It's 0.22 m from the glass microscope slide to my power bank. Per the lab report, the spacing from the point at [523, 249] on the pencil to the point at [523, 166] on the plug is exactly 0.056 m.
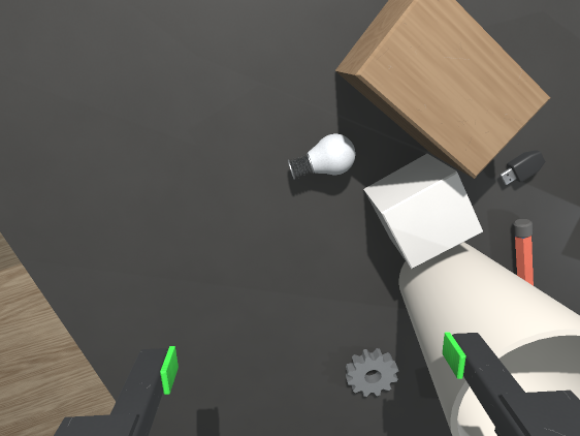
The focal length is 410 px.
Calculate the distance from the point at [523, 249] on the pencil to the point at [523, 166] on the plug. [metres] 0.056 m
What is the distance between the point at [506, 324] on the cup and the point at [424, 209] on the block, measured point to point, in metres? 0.069 m
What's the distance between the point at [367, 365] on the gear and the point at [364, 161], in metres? 0.149 m
